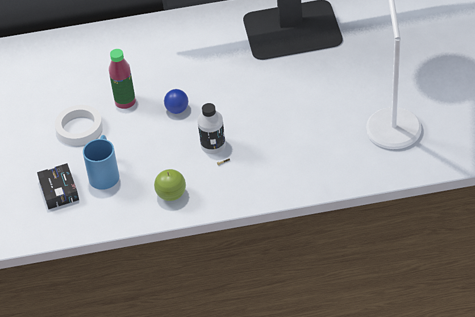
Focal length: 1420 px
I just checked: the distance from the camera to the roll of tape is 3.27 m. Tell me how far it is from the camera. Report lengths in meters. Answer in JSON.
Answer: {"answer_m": 3.27}
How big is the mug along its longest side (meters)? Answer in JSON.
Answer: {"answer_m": 0.11}
